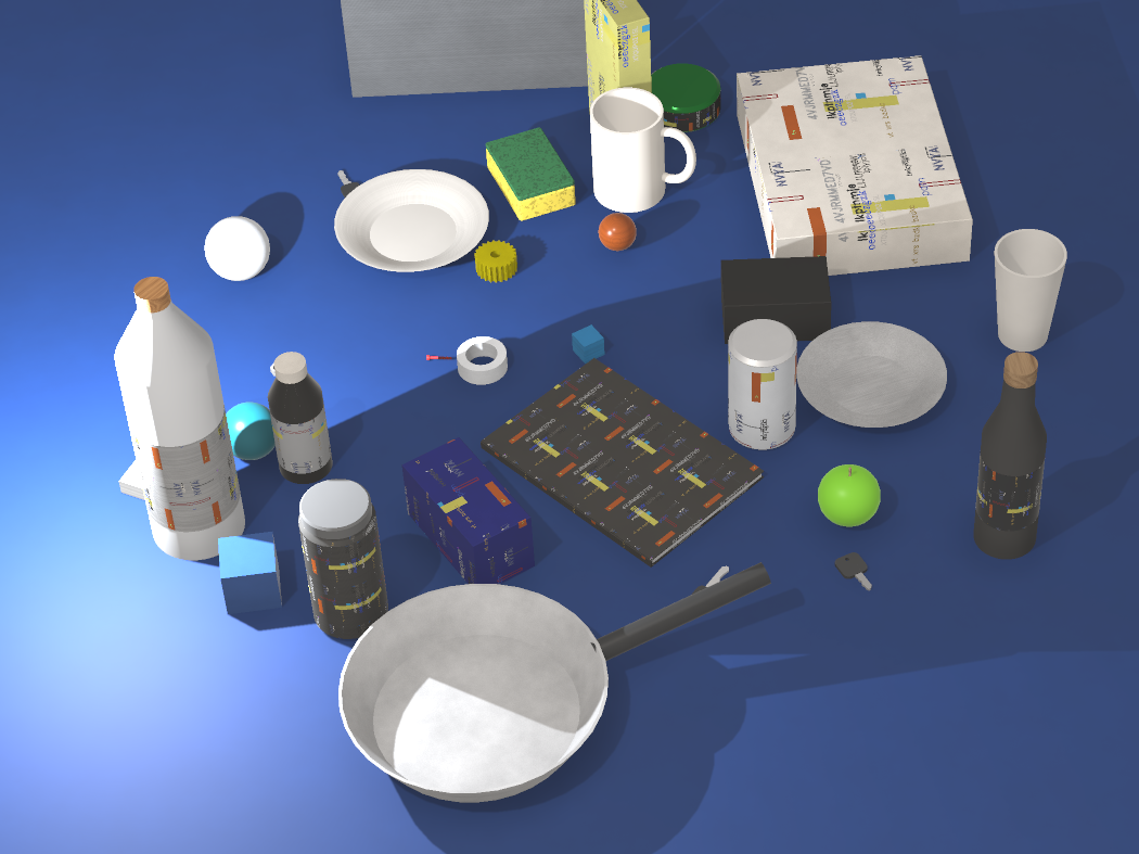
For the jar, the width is 0.2 ft.
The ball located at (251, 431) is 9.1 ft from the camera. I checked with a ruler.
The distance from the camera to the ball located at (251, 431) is 9.1 ft.
